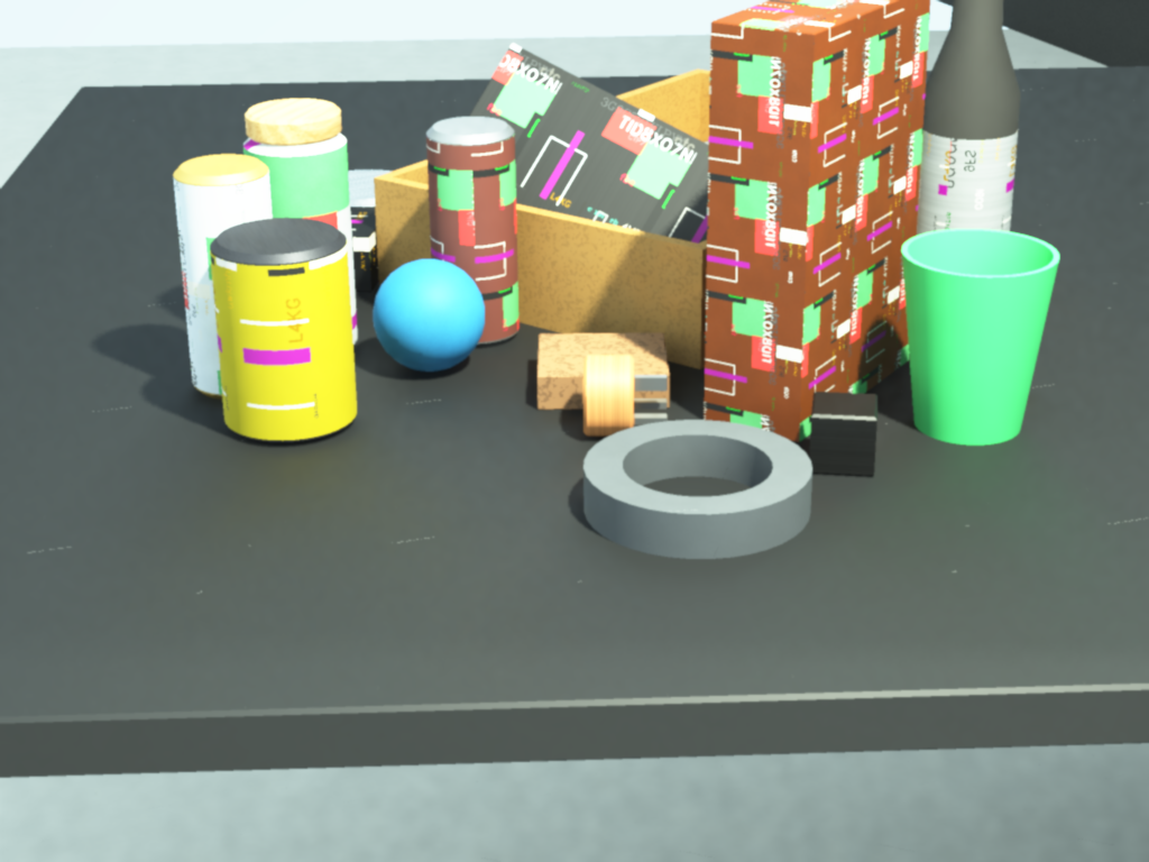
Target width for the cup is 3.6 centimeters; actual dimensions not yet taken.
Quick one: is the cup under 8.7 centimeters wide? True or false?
True.
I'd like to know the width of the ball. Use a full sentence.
Measured across, the ball comes to 6.5 centimeters.
